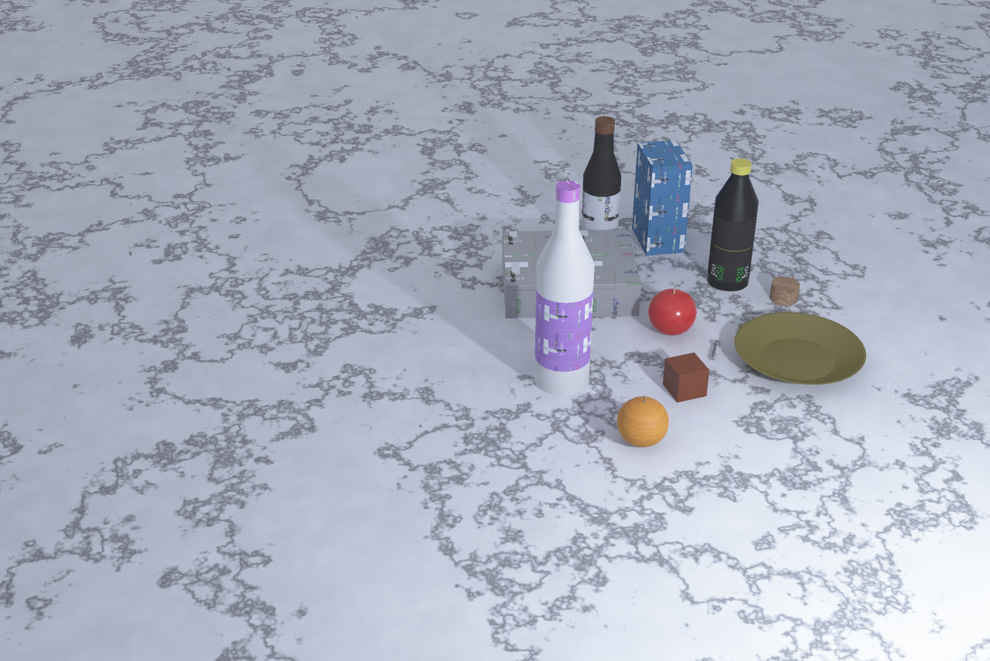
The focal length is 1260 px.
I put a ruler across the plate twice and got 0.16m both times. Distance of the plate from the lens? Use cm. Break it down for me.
Real span ≈ 16.0 cm (from the question)
Opposite edges: (735, 341), (866, 354)
Span in pixels = √((866 - 735)² + (354 - 341)²) = 132 px
Distance from the camera = focal length × real span / span in pixels = 1260 × 16.0 / 132 = 152.7 cm
